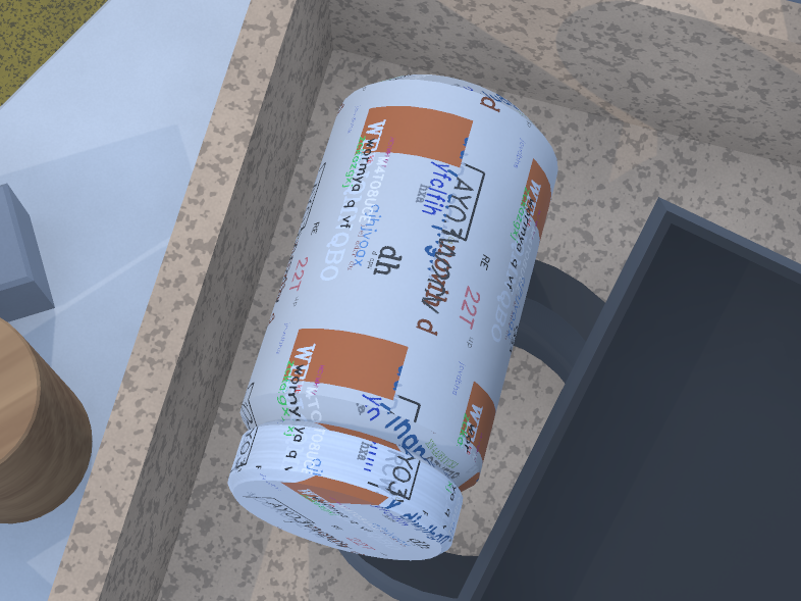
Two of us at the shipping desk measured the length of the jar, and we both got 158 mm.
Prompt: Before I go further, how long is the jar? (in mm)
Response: I'll go with the given 158 mm.

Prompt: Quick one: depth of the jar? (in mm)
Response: The camera is 426 mm from the jar.

